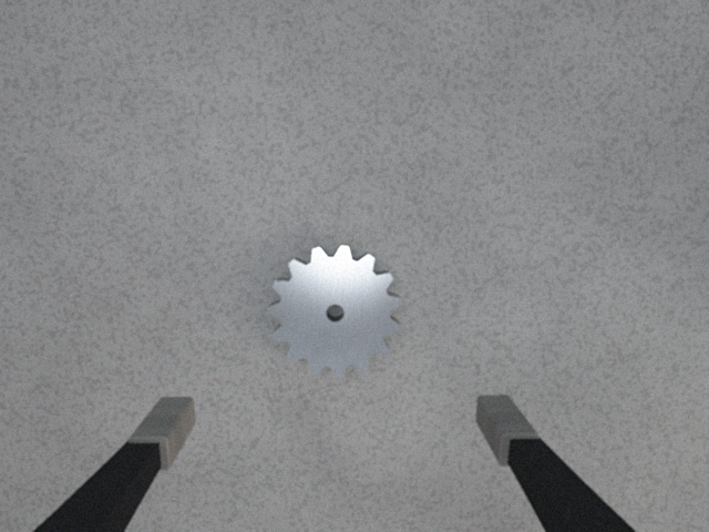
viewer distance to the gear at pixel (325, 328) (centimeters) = 17.4
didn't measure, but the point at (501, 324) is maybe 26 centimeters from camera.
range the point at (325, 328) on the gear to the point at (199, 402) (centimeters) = 6.5
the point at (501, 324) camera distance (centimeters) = 18.5
